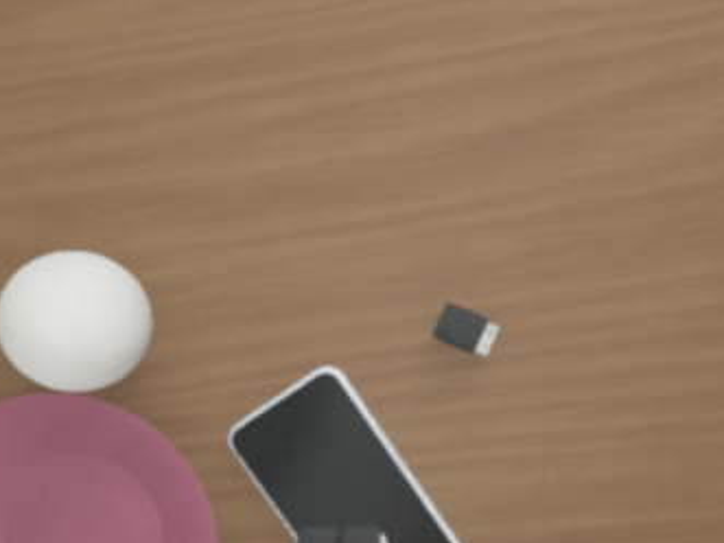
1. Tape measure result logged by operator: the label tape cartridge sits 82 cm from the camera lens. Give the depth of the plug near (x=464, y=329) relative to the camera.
Maybe 31.4 cm.
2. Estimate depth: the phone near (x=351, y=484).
That's 32.2 cm.
